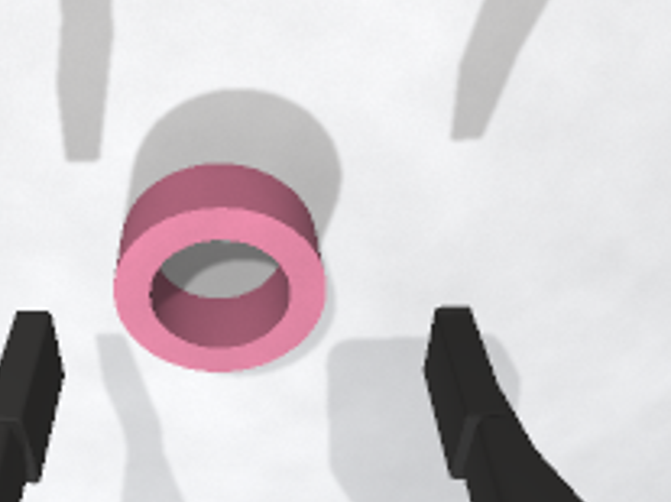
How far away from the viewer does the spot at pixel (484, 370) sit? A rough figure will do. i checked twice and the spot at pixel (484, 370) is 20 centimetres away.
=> 20 centimetres
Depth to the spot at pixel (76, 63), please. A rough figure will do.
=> 22 centimetres
